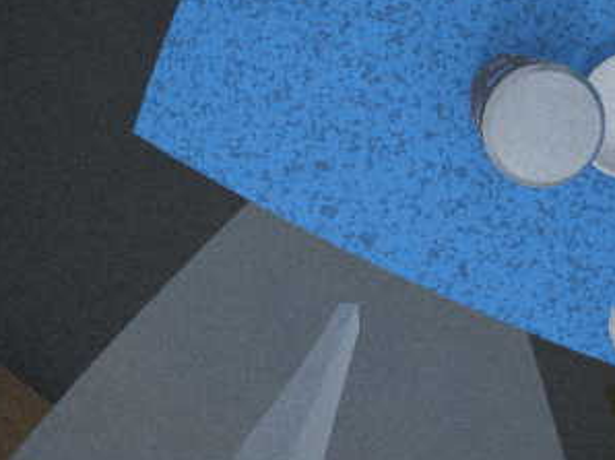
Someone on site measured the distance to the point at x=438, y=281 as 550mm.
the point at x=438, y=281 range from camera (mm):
550
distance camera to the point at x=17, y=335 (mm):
2856
